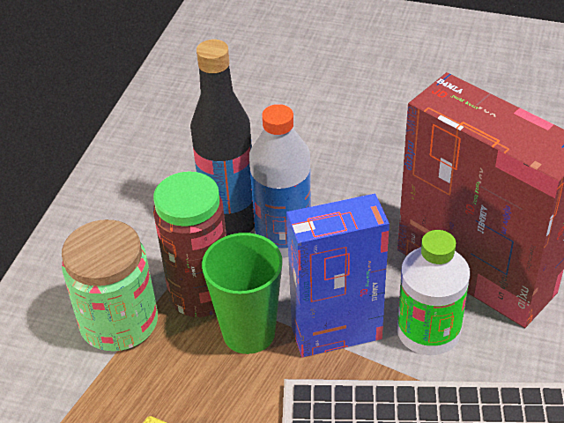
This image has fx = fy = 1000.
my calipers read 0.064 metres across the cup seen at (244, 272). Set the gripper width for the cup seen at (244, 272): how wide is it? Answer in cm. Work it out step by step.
Physical size = 6.4 cm (given)
So the width is 6.4 cm.
